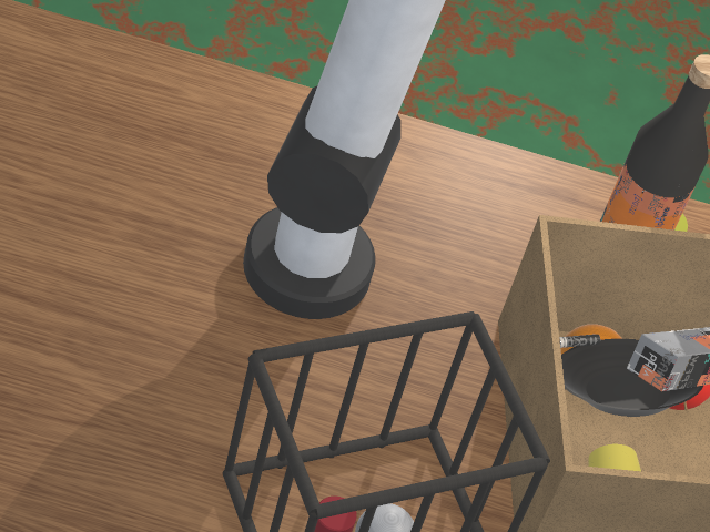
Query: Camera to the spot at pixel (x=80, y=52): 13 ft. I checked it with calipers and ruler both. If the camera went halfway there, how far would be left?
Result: 6.5 ft
